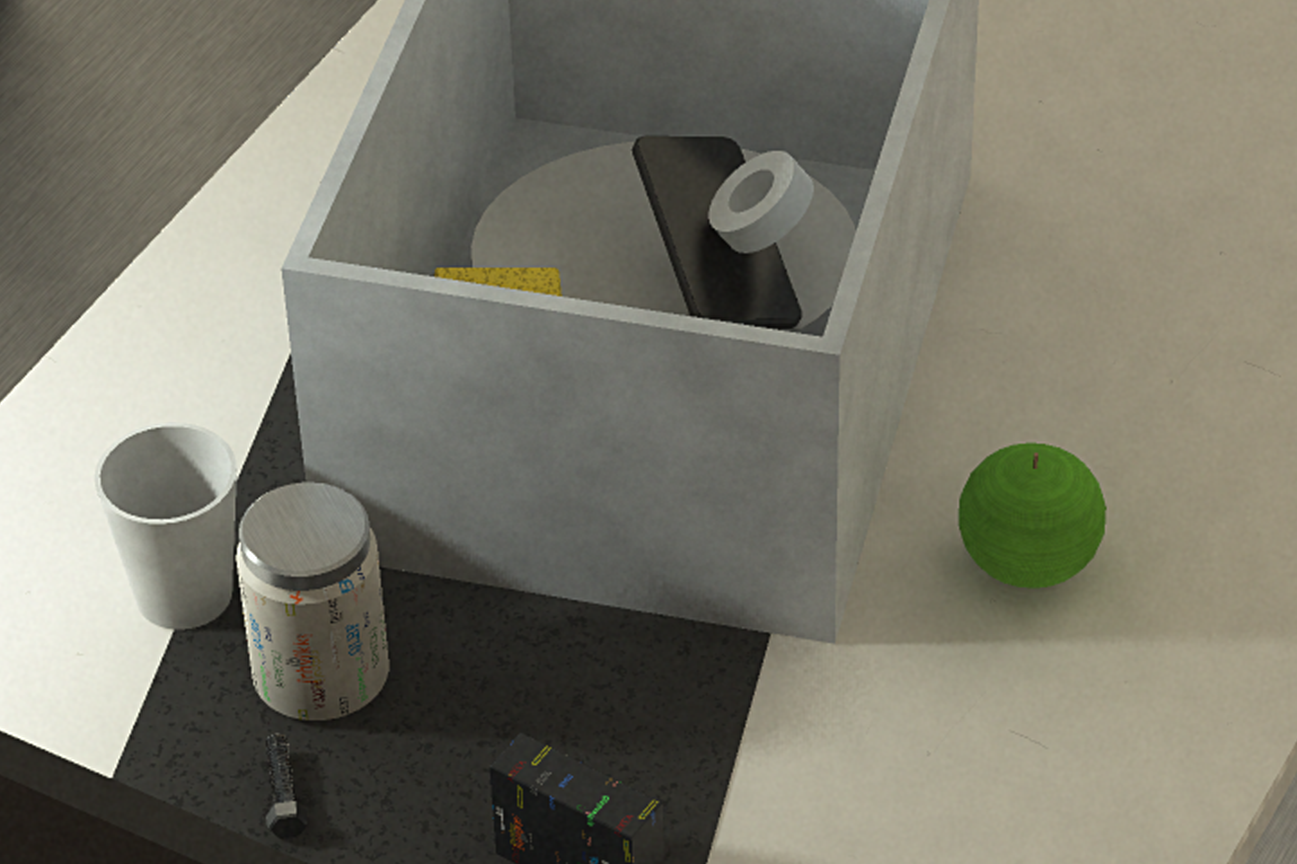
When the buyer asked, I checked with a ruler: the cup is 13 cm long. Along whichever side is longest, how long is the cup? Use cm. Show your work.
Physical span ≈ 13.0 cm (from the question)
No estimate is needed, so the answer is 13.0 cm.
